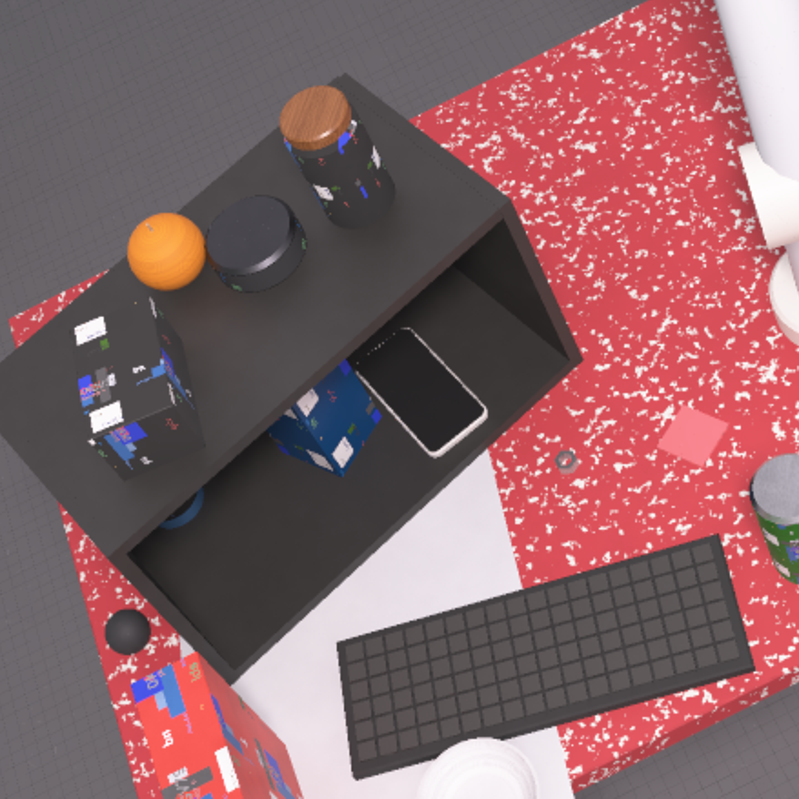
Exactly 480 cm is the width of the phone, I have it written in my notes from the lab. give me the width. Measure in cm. It looks closer to 7 cm, so I'd double-check that 480 cm.
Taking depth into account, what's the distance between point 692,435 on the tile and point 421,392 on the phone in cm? I'd say 27 cm.
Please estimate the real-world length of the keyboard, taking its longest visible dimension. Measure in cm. About 36 cm, I think.
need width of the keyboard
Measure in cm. Looks like 13 cm.
